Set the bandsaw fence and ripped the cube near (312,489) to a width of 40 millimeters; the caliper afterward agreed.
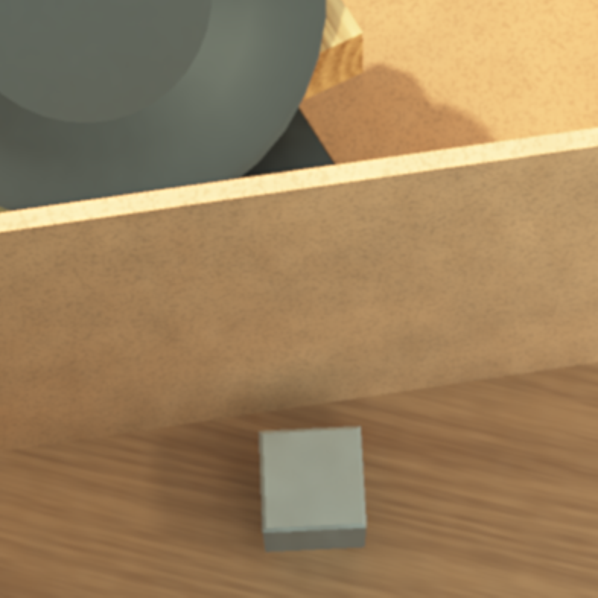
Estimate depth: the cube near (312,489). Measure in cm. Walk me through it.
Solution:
Real size ≈ 4.0 cm (your figure)
Opposite edges: (262, 491), (362, 486)
Size in the image = √((362 - 262)² + (491 - 486)²) = 100 px
Focal length ≈ 1980 px
Depth = focal length · real size / size in the image = 1980 · 4.0 / 100 = 79.2 cm
